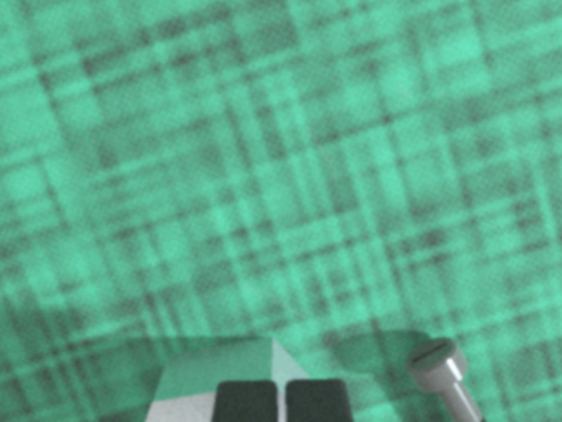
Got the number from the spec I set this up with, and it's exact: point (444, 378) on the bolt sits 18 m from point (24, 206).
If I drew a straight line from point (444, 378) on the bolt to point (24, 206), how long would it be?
It looks closer to 0.09 m, so I'd double-check that 18 m.
